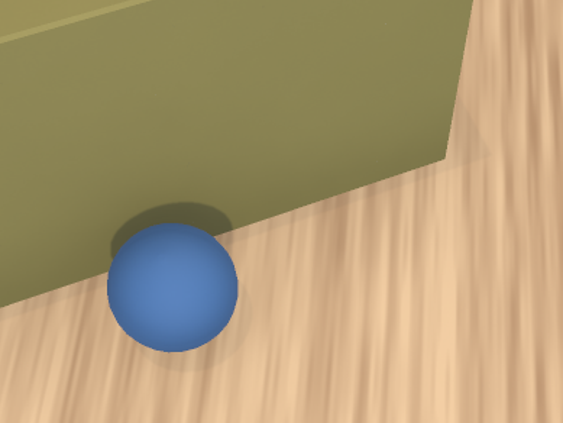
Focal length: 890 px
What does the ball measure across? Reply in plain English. The span of the ball from edge to edge is 33 millimetres.
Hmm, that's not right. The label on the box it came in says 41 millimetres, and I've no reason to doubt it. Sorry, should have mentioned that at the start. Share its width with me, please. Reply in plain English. Measured across, the ball comes to 41 millimetres.
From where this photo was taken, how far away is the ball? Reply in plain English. In camera coordinates, the ball has a depth of 275 millimetres.
